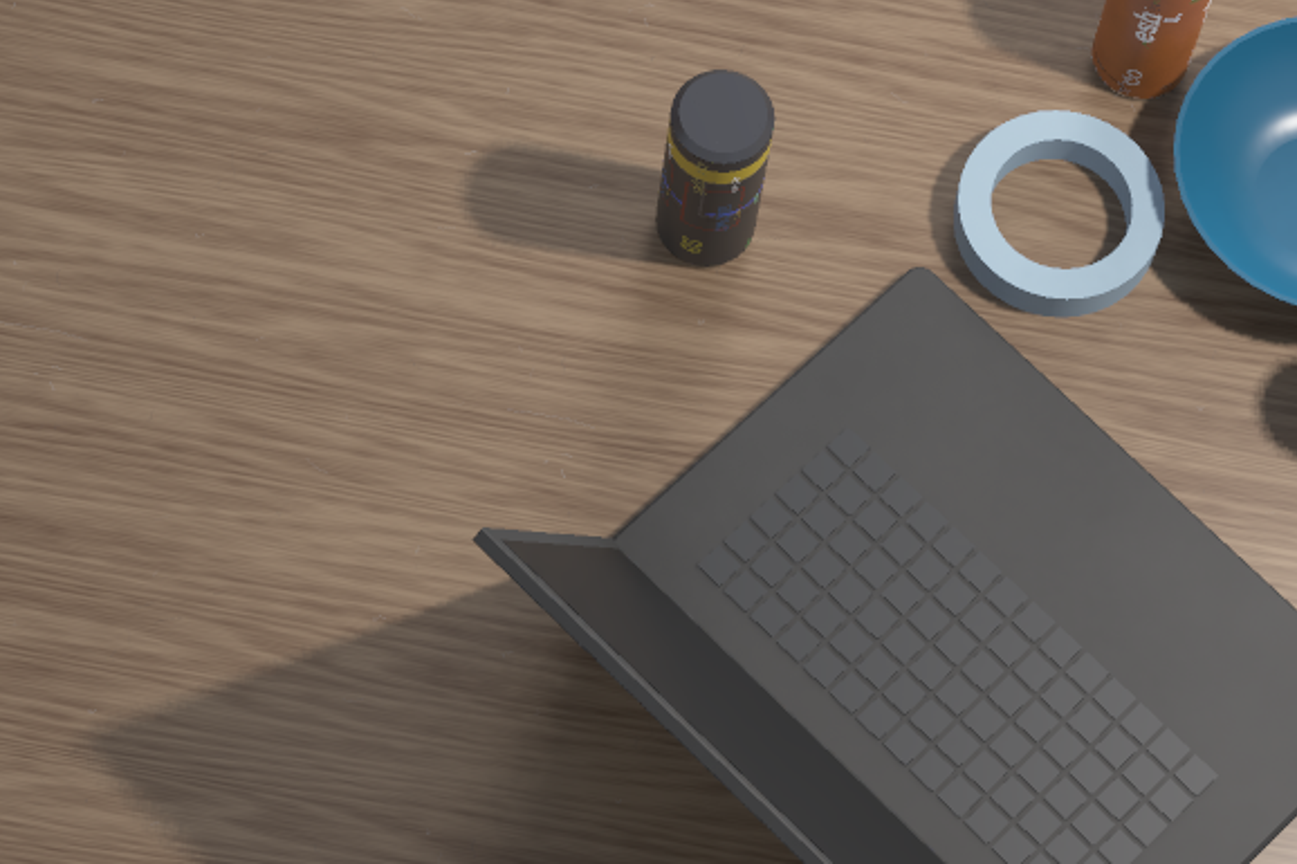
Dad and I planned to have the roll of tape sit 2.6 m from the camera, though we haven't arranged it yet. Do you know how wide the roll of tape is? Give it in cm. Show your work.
Distance ~ 263.1 cm
Edge pixels: (958, 188), (1158, 238)
Span in pixels = sqrt((1158 - 958)**2 + (238 - 188)**2) = 206 px
Focal length ~ 4970 px
Real span = distance * span in pixels / focal length = 263.1 * 206 / 4970 = 10.9 cm
